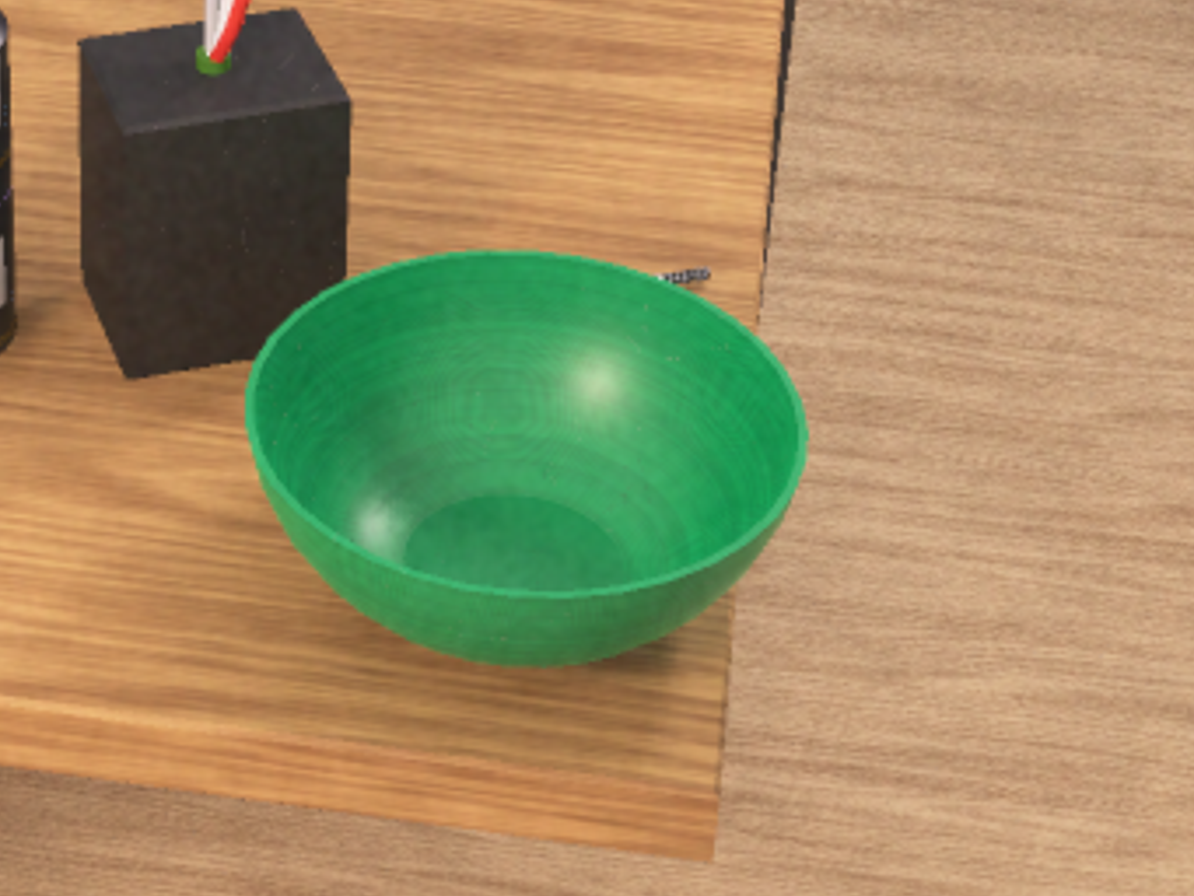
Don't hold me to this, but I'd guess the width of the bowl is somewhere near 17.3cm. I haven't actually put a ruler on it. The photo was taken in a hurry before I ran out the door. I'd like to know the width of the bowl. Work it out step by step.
Depth ≈ 109.9 cm
Endpoints: (253, 458), (803, 458)
Apparent size = 803 - 253 = 550 px
Focal length ≈ 3460 px
Physical size = depth * apparent size / focal length = 109.9 * 550 / 3460 = 17.5 cm
